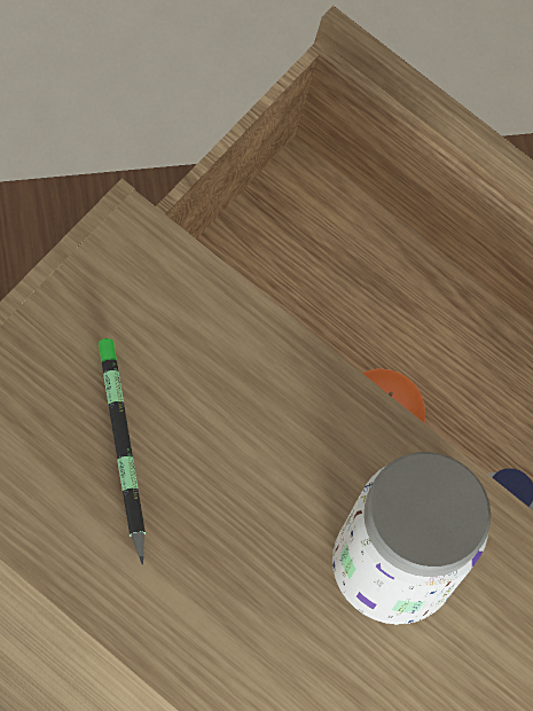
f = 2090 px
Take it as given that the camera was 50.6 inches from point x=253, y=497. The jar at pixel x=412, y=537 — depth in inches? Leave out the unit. 46.1
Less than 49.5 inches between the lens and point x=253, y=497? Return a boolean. False
